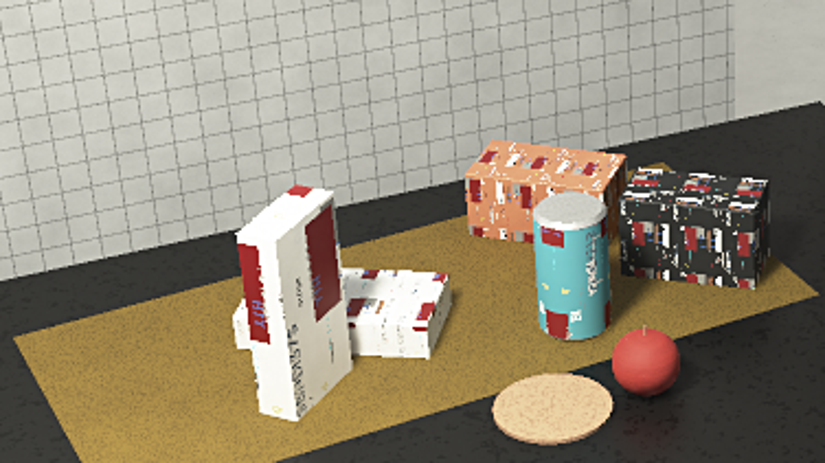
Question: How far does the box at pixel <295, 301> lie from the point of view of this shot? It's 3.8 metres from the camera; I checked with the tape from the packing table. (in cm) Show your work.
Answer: Distance ≈ 380.0 cm (from the question)
Answer: 380.0 cm
